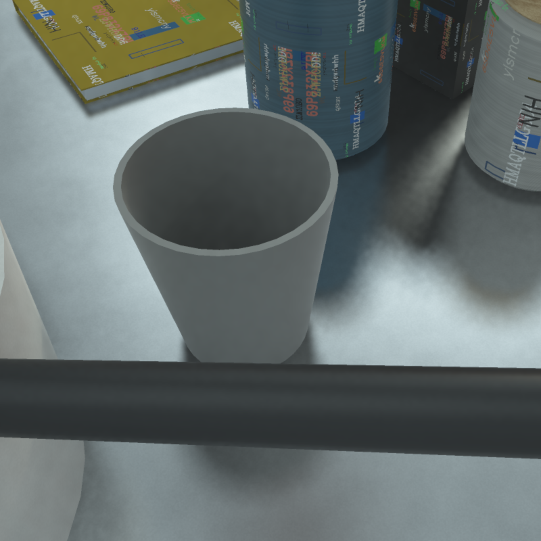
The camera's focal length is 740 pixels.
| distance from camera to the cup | 35 centimeters |
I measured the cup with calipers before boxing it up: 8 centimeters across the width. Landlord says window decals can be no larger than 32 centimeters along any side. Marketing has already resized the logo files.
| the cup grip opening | 8 centimeters |
